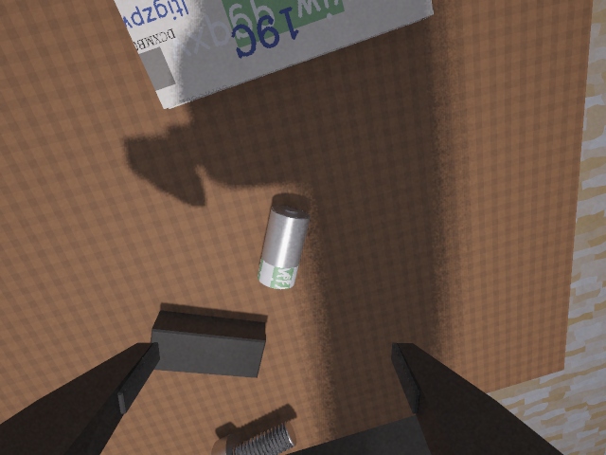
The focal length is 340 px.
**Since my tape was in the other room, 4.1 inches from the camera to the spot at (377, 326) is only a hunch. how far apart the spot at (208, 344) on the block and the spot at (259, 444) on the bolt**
4.2 inches

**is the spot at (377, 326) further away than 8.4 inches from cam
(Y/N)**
Y

